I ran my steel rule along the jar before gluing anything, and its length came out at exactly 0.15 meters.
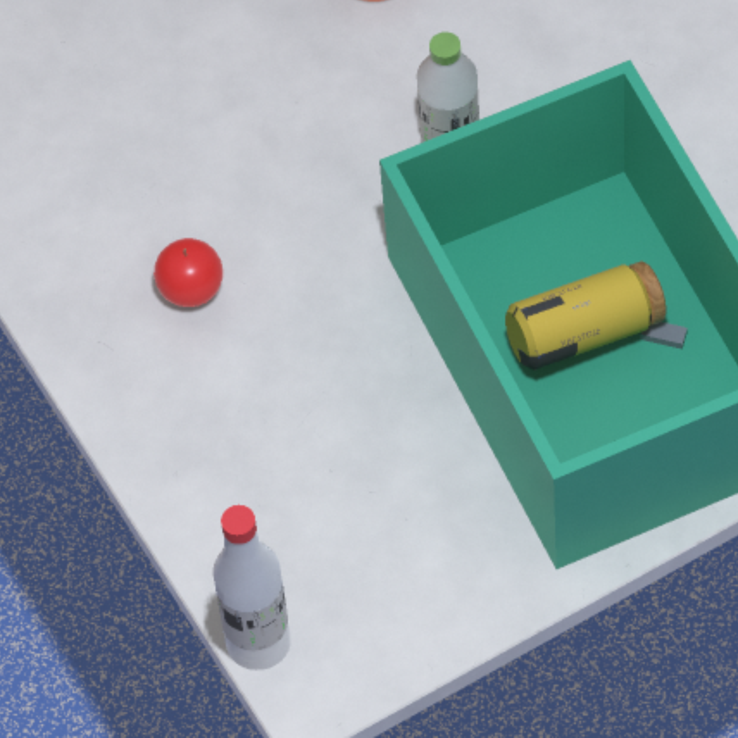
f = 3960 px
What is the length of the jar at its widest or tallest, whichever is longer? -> No need to estimate: it's 0.15 meters.
